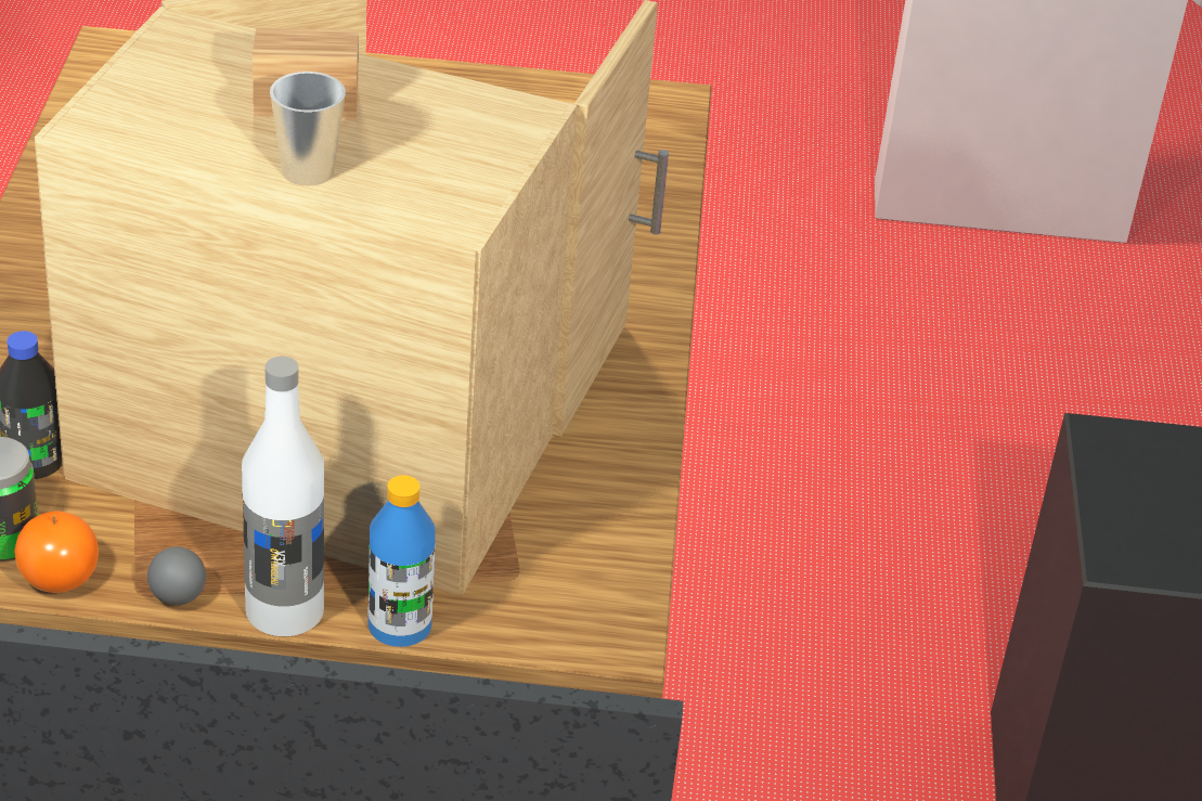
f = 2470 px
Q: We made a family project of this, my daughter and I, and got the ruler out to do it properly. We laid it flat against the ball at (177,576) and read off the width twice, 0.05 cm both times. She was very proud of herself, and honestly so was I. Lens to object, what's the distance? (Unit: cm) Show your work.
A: 0.05 cm can't be right, so I'll go by the picture.
Actual span ~ 5.5 cm
Opposite edges: (147, 576), (205, 576)
Apparent span = 205 - 147 = 58 px
Distance from the camera = focal length * actual span / apparent span = 2470 * 5.5 / 58 = 234.2 cm
